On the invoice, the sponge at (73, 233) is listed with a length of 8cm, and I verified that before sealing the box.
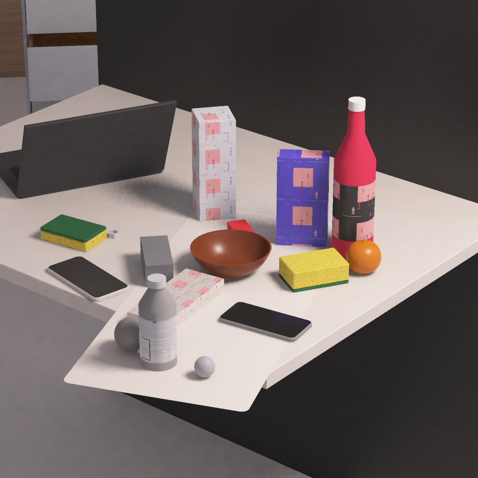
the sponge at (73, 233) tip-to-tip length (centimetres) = 8
